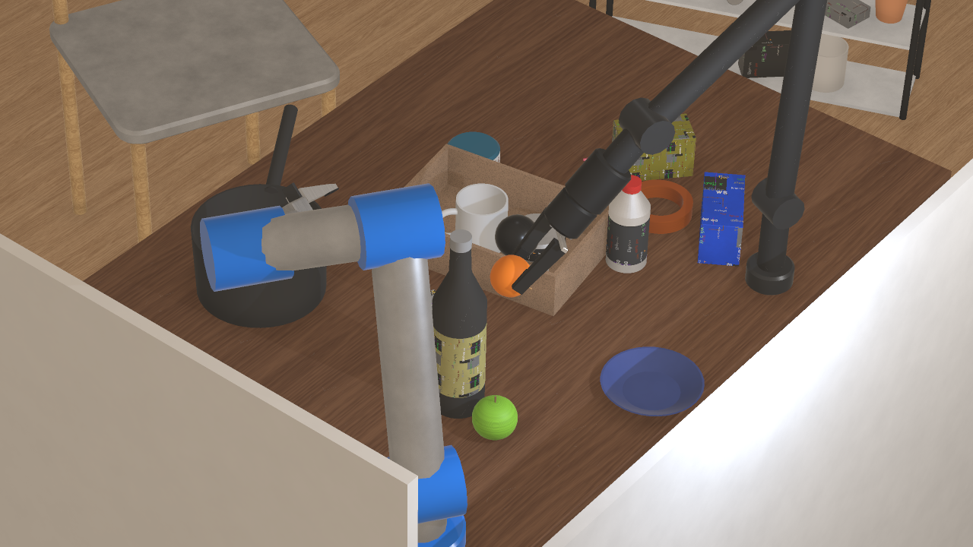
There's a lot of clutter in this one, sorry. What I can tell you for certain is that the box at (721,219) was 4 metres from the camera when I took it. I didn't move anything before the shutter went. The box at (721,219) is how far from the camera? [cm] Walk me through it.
Distance from the camera = 400.0 cm (your figure)
Answer: 400.0 cm
